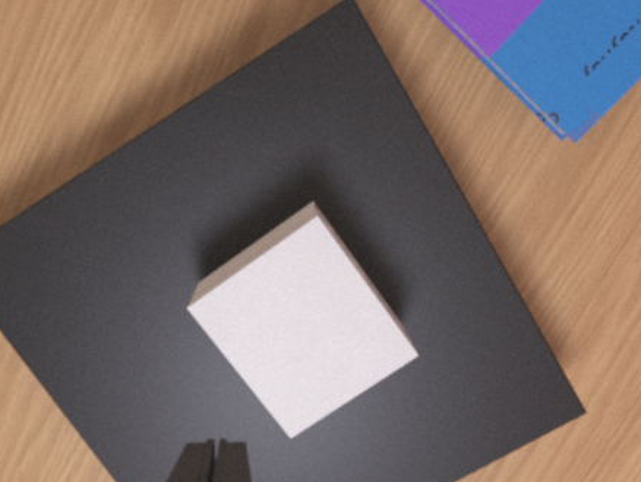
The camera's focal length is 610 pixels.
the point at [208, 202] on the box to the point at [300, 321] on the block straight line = 4.8 centimeters
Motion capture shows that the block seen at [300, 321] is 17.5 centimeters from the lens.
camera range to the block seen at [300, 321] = 17.5 centimeters
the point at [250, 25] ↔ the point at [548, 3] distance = 9.5 centimeters
